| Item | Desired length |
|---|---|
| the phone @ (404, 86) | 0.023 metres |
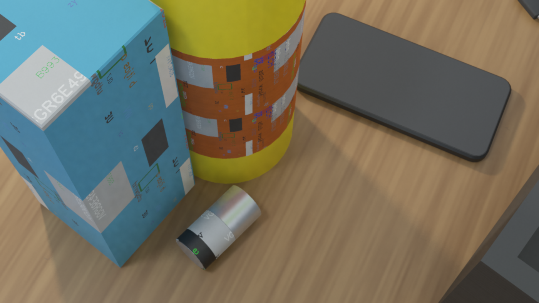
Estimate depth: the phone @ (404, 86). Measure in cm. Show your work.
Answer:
Physical size ≈ 14.2 cm
Edges: (306, 47), (498, 124)
Size in the image = √((498 − 306)² + (124 − 47)²) = 207 px
Focal length ≈ 760 px
Depth = focal length × physical size ÷ size in the image = 760 × 14.2 ÷ 207 = 52.1 cm
